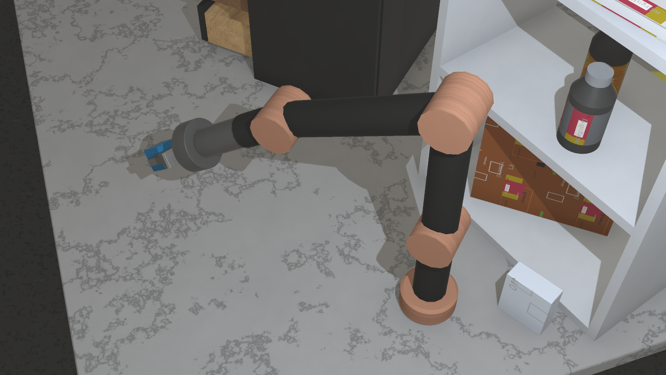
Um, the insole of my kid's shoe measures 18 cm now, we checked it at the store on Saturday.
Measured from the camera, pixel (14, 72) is 239 cm away.
